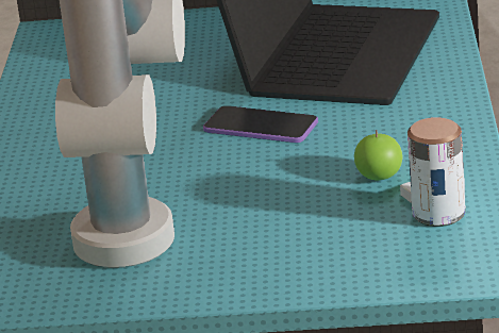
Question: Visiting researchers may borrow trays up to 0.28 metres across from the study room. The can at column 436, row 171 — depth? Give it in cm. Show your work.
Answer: Real size ≈ 13.3 cm
Edges: (433, 118), (439, 225)
Size in pixels = sqrt((439 - 433)^2 + (225 - 118)^2) = 107 px
Focal length ≈ 1790 px
Depth = focal length * real size / size in pixels = 1790 * 13.3 / 107 = 222.5 cm
